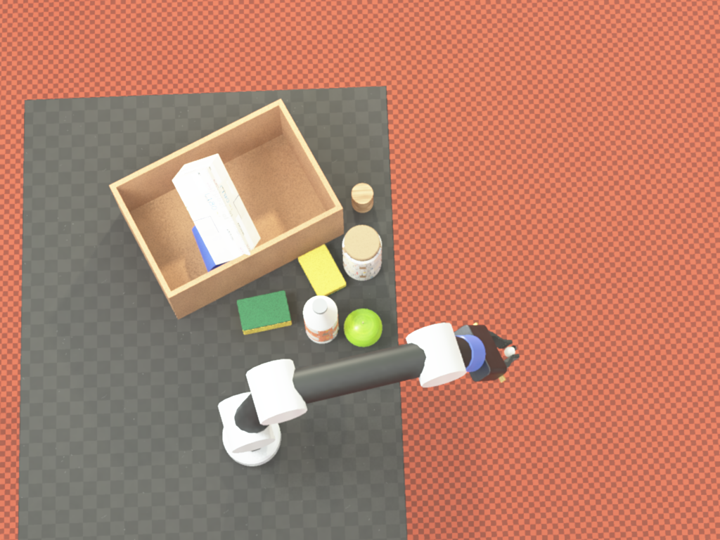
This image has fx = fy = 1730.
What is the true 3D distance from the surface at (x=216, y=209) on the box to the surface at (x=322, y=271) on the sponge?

0.29 m

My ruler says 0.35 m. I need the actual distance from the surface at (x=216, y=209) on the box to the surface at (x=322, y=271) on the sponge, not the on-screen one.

0.35 m

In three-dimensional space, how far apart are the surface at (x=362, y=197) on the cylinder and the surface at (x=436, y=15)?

1.51 m

